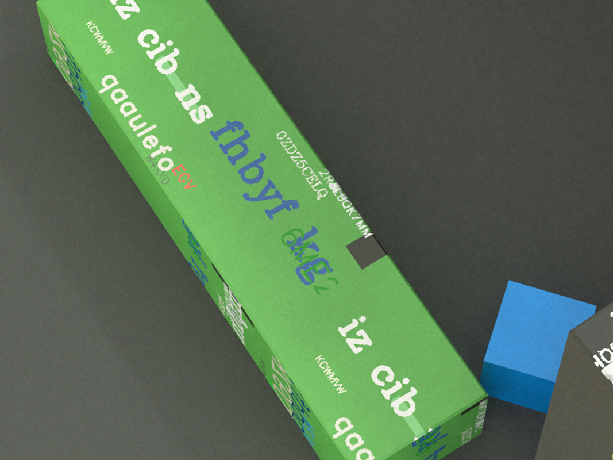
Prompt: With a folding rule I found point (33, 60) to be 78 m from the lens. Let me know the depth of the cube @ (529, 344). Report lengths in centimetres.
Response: roughly 70 centimeters

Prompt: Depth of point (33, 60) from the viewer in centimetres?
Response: Roughly 78 centimeters. The 78 m figure must have the wrong number or unit.

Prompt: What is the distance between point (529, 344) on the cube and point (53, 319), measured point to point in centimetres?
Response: roughly 16 centimeters

